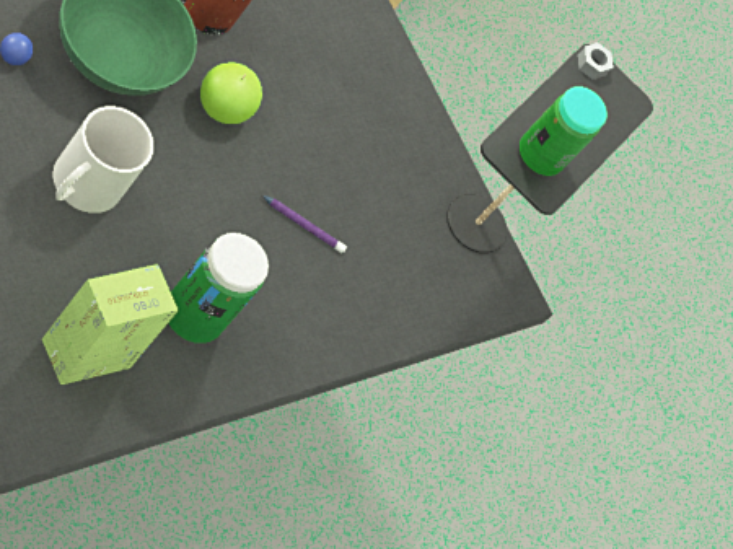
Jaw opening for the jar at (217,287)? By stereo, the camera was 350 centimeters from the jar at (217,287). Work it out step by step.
Distance: about 350.0 cm (your figure)
Endpoints: (192, 267), (240, 308)
Span in the image = sqrt((240 - 192)^2 + (308 - 267)^2) = 63 px
Focal length: about 2910 px
Real span = distance * span in the image / focal length = 350.0 * 63 / 2910 = 7.6 cm
